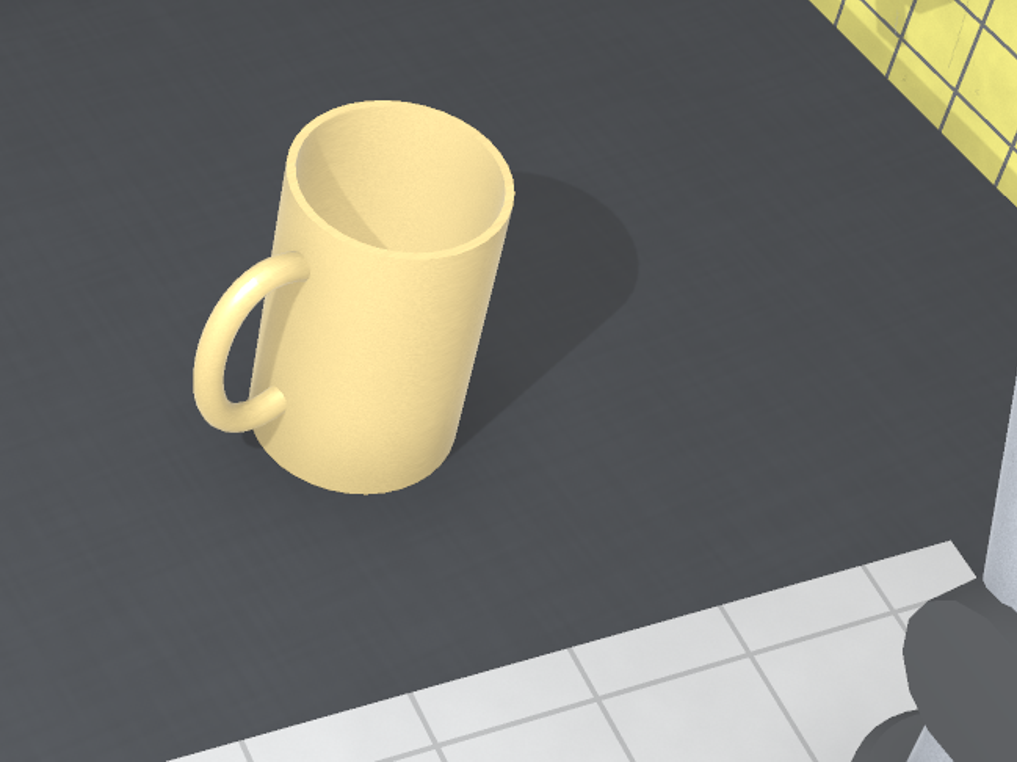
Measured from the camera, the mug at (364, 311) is 80.5 centimeters away.
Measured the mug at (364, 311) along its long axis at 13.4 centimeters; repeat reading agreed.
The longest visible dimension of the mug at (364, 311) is 13.4 centimeters.
